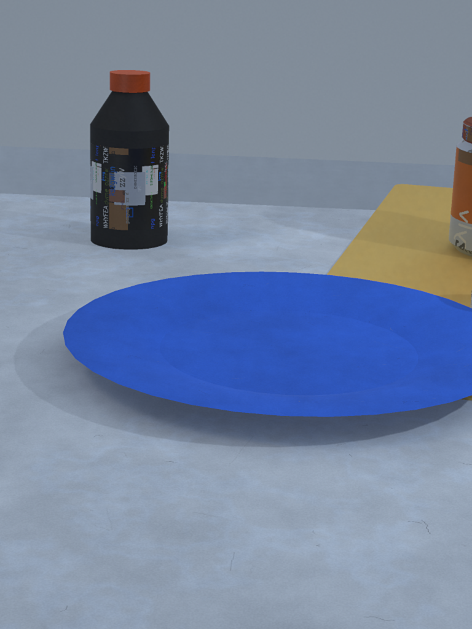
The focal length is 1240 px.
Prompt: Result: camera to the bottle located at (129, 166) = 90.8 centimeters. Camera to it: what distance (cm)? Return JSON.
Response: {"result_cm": 90.8}

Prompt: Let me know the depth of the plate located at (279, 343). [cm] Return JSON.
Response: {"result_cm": 71.3}

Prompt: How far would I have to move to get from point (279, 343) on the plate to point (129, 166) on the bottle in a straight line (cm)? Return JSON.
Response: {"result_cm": 25.4}

